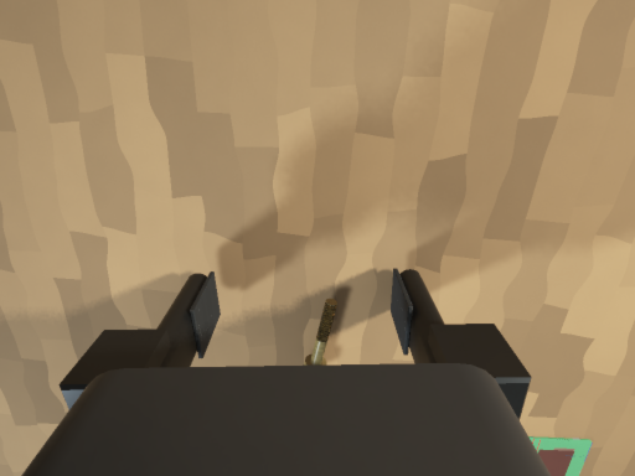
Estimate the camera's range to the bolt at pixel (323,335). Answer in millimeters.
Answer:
180 millimeters
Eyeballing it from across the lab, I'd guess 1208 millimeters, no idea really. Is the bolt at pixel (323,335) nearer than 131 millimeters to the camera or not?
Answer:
no
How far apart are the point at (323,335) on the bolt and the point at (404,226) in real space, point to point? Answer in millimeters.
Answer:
65 millimeters
